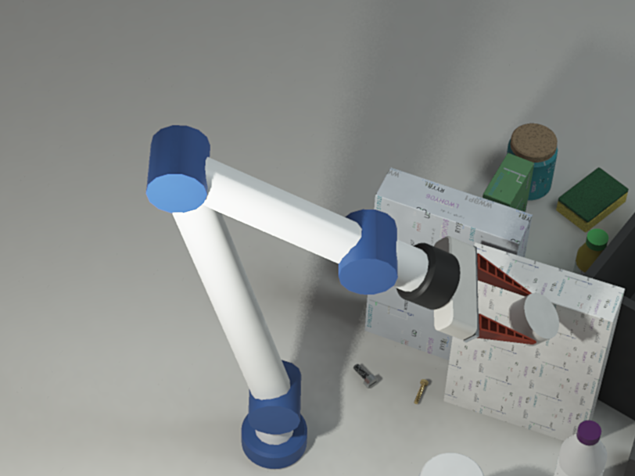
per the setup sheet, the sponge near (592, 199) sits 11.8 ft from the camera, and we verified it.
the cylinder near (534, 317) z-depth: 9.7 ft
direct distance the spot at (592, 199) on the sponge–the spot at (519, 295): 2 ft
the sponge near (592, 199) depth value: 11.8 ft
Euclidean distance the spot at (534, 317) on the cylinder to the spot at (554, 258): 2 ft
